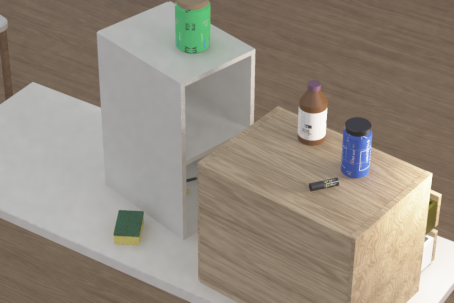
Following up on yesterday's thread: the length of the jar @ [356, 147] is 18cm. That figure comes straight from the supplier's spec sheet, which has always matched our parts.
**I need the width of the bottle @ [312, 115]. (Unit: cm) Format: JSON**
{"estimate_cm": 8}

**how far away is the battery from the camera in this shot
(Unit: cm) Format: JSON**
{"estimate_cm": 386}

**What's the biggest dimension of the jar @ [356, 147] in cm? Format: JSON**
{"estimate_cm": 18}

